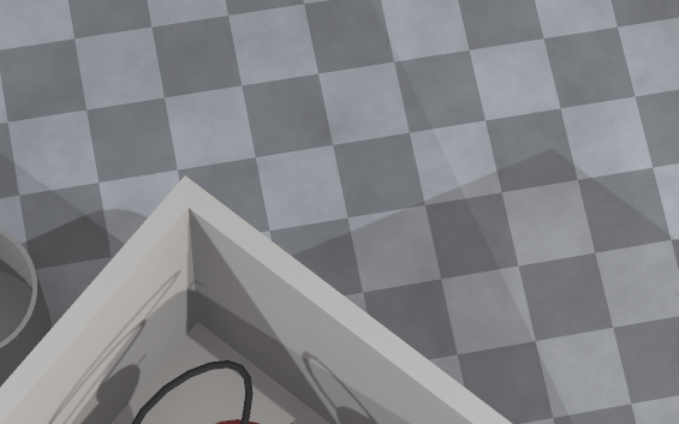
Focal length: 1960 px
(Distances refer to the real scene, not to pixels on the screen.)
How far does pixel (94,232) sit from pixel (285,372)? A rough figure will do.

about 17 cm

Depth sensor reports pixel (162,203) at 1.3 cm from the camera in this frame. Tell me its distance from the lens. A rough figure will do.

About 106 cm, going by the photo. Is 1.3 cm a typo?

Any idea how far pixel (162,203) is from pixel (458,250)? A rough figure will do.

about 29 cm

